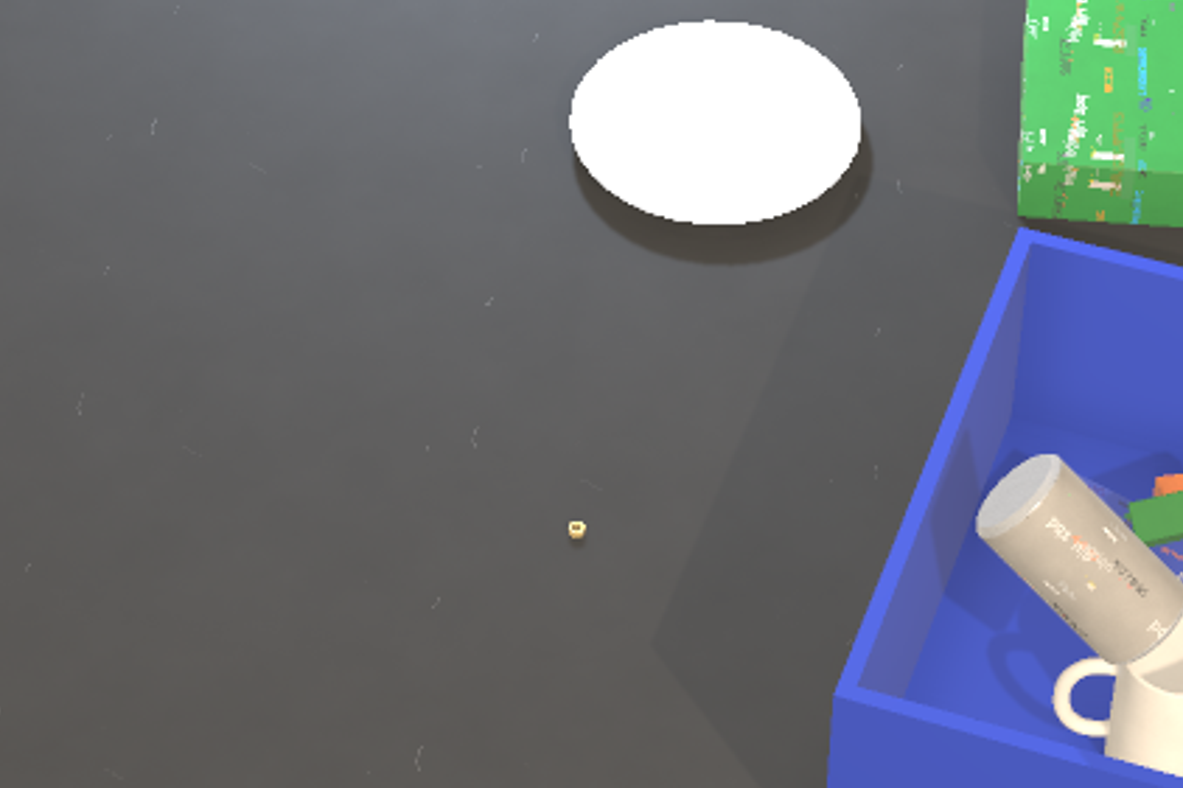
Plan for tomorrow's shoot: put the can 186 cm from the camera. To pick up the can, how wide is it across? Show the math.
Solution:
Distance ≈ 232.2 cm
Endpoints: (1044, 598), (1119, 523)
Size in the image = √((1119 - 1044)² + (598 - 523)²) = 106 px
Focal length ≈ 3950 px
Real size = distance × size in the image / focal length = 232.2 × 106 / 3950 = 6.2 cm
